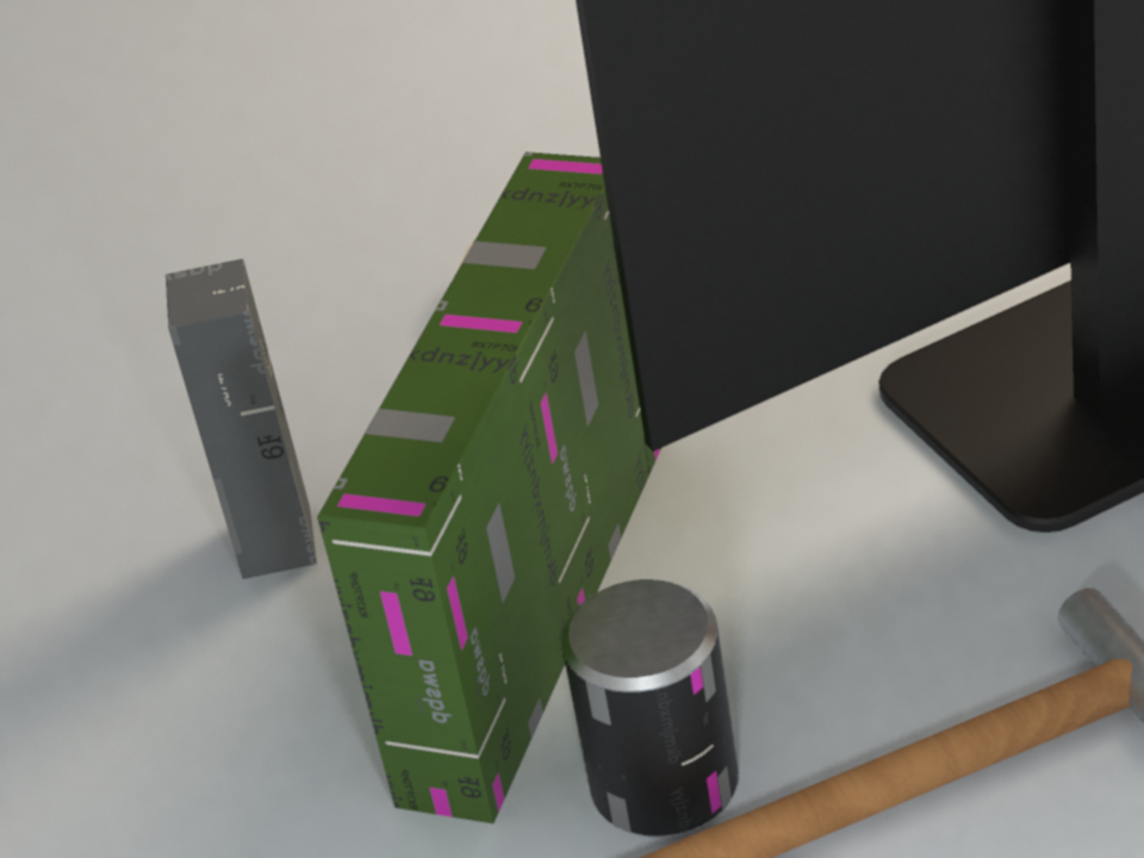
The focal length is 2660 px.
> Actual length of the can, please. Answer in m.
0.13 meters, roughly.
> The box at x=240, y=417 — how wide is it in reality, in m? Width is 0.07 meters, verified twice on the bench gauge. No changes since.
From what you told me, 0.07 meters.
